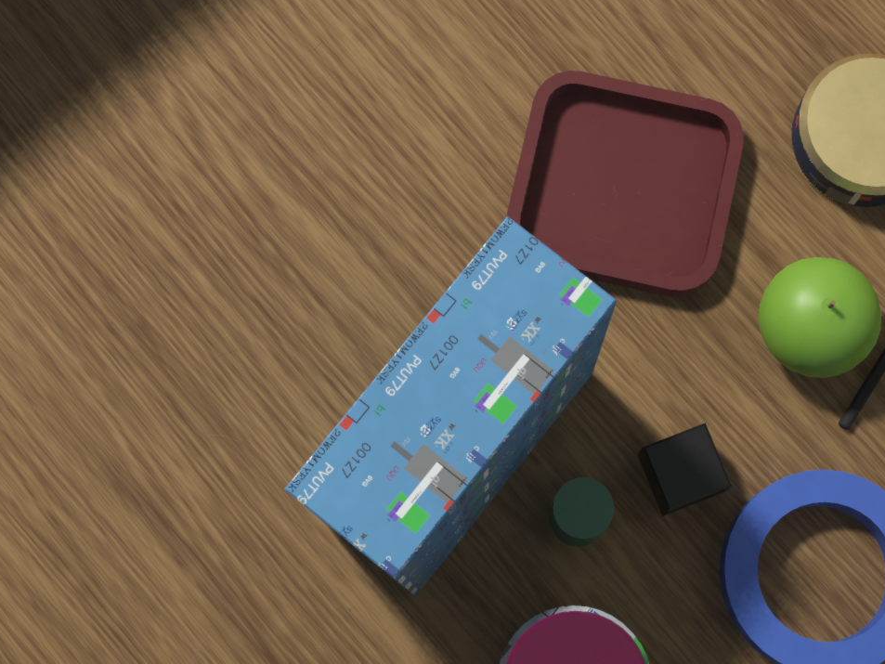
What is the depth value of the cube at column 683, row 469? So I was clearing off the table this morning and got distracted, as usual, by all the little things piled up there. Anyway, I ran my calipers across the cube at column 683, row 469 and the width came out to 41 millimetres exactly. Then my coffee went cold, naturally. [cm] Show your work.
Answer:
Physical size ≈ 4.1 cm (your figure)
Opposite edges: (649, 483), (718, 455)
Size in pixels = sqrt((718 - 649)^2 + (483 - 455)^2) = 74 px
Focal length ≈ 1760 px
Distance from the camera = focal length * physical size / size in pixels = 1760 * 4.1 / 74 = 97.5 cm
